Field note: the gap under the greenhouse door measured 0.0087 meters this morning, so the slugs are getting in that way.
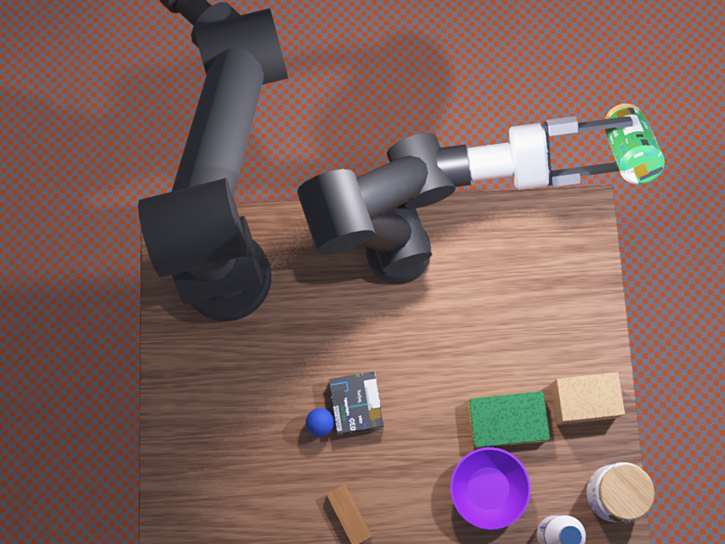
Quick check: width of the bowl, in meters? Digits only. 0.12
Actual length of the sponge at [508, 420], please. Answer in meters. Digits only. 0.12
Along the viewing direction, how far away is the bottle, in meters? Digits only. 1.39
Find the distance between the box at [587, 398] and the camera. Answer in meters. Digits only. 1.5
